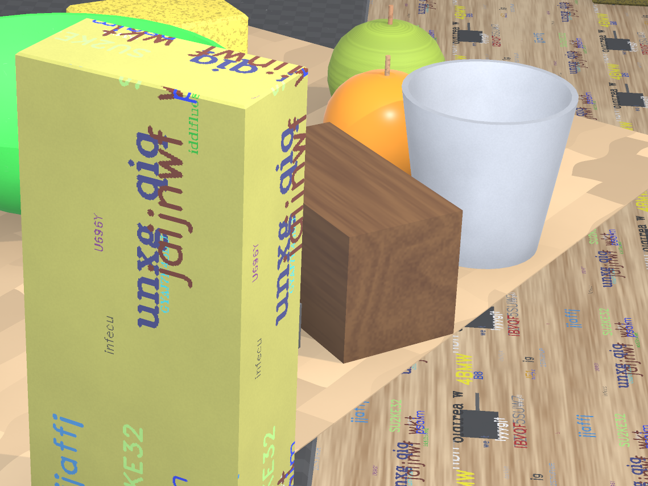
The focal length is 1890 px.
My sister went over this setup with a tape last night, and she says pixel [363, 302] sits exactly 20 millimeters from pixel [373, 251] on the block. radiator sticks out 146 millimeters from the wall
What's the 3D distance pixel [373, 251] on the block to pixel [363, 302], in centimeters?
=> 2 centimeters.
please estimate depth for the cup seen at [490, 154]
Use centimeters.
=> 72.3 centimeters.
